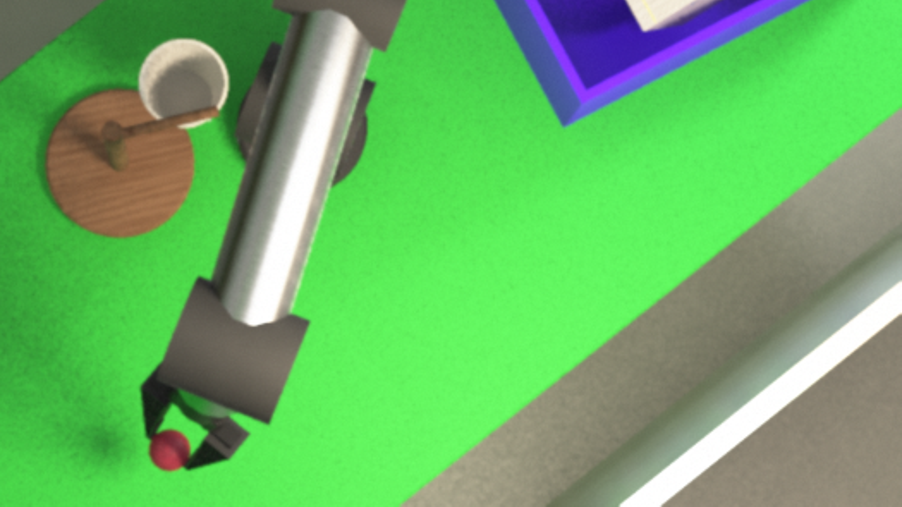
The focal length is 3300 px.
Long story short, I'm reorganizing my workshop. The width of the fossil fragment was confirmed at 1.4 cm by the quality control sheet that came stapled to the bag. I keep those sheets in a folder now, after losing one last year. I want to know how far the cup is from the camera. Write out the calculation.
True size ~ 7.9 cm
Edge pixels: (140, 83), (223, 70)
Size in the image = sqrt((223 - 140)**2 + (83 - 70)**2) = 84 px
Depth = focal length * true size / size in the image = 3300 * 7.9 / 84 = 310.4 cm
